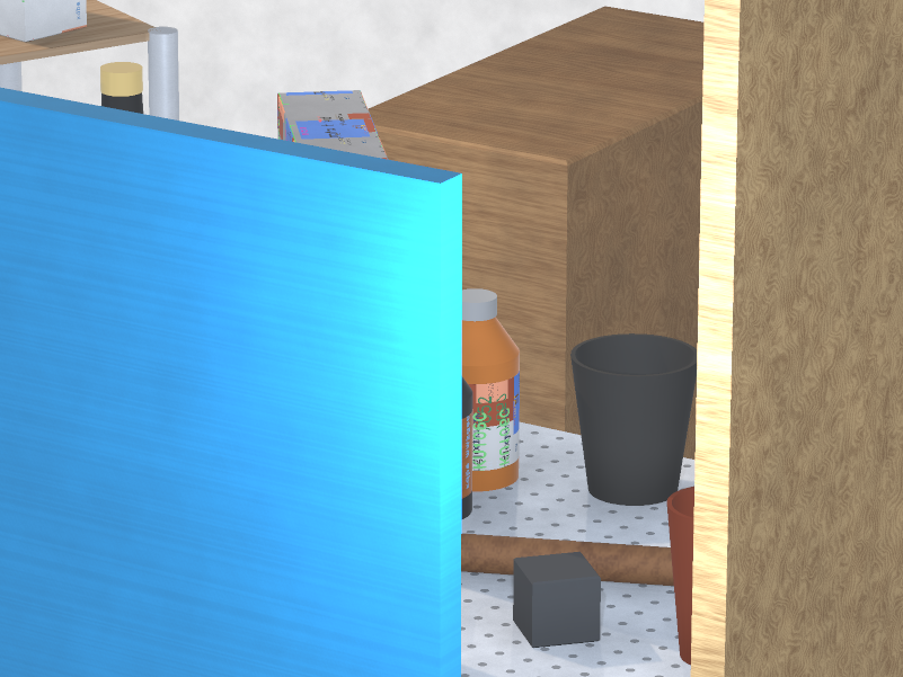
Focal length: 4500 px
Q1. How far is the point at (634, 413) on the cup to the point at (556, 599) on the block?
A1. about 0.24 meters

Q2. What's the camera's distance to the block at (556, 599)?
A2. about 2.78 meters

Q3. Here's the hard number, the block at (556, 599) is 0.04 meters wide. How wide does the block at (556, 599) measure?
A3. 0.04 meters

